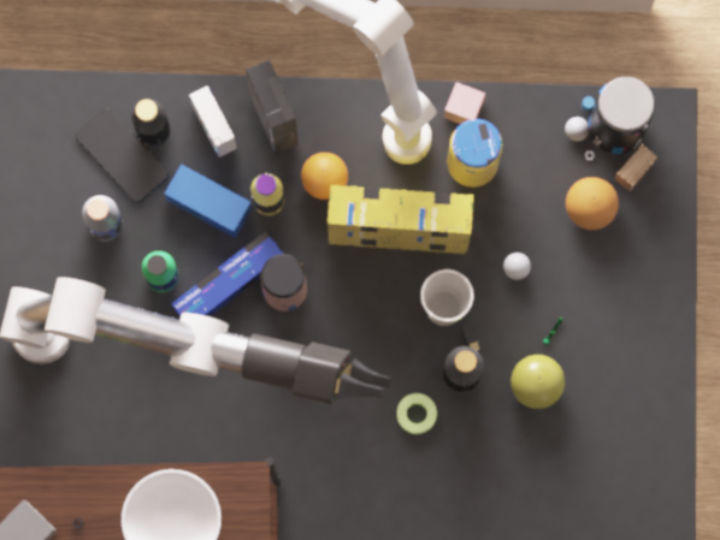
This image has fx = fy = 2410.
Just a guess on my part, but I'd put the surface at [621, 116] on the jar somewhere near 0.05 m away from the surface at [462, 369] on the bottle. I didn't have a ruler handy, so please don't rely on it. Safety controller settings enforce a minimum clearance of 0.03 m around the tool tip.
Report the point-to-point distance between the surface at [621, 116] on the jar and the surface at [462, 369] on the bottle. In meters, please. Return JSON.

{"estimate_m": 0.44}

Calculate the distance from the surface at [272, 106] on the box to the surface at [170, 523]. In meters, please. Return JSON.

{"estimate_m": 0.65}

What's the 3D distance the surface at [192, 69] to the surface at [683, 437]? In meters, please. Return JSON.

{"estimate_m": 1.31}

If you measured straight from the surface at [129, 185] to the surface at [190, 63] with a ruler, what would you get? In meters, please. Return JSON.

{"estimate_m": 0.83}

